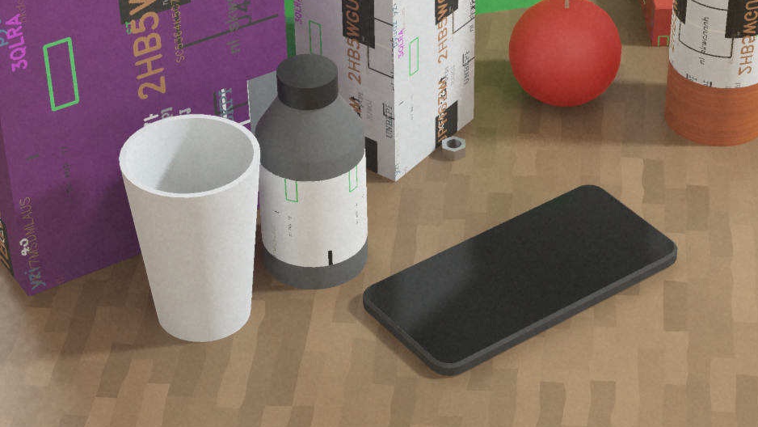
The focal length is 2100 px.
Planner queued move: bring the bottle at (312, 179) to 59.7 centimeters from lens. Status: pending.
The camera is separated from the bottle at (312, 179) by 103.6 centimeters.
